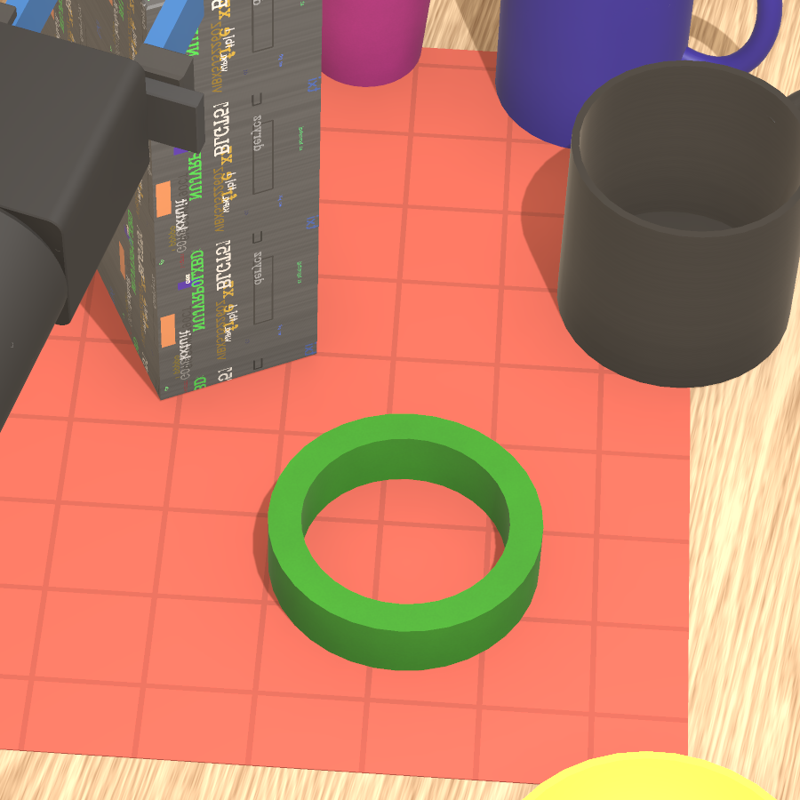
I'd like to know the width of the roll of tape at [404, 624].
0.1 meters.
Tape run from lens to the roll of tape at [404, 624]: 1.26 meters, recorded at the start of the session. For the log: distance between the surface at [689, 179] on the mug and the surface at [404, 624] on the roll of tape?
0.25 meters.
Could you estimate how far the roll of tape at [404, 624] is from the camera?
1.26 meters.
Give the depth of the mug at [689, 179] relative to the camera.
1.4 meters.
